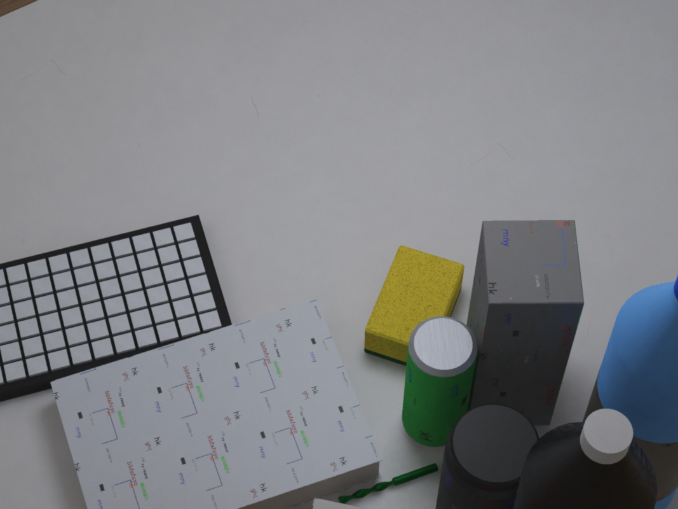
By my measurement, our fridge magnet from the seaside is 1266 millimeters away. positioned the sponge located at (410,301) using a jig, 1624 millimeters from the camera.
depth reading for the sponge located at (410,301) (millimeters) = 1624
